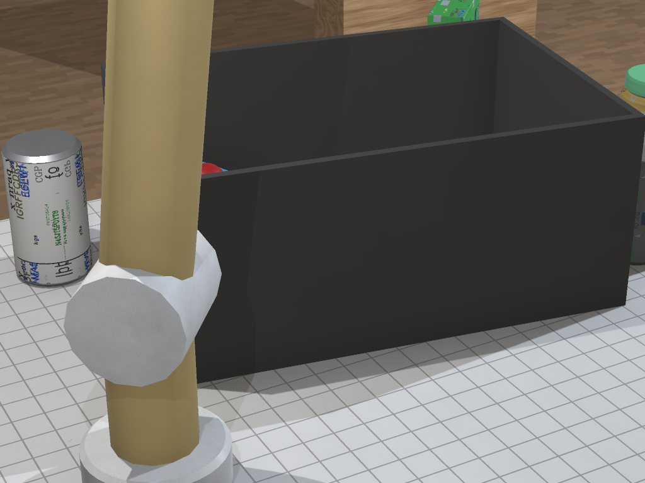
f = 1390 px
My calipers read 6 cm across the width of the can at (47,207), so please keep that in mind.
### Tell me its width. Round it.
6 cm

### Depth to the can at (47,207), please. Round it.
107 cm

